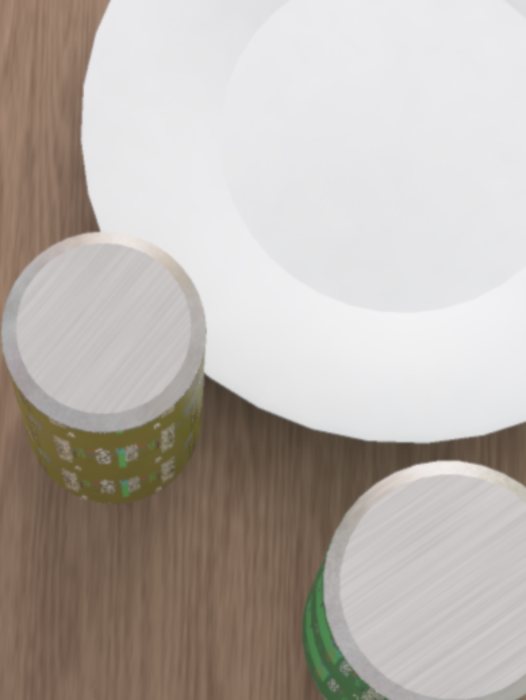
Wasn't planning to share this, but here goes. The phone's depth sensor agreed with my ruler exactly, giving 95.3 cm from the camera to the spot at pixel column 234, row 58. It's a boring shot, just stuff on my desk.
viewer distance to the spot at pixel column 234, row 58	95.3 cm
